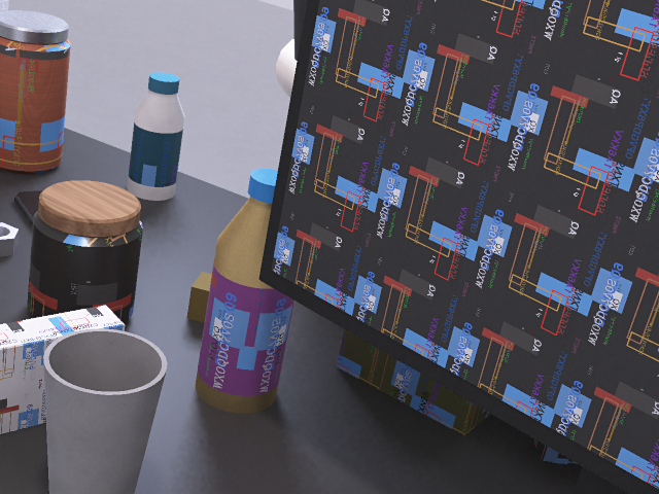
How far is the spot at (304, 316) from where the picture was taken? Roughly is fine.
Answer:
88 centimeters
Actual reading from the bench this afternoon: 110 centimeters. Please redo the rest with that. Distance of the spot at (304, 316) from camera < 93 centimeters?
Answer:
no
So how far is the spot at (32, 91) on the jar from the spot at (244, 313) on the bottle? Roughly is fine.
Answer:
54 centimeters
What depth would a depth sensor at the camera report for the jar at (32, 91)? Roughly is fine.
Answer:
125 centimeters
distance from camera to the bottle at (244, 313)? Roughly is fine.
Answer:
87 centimeters
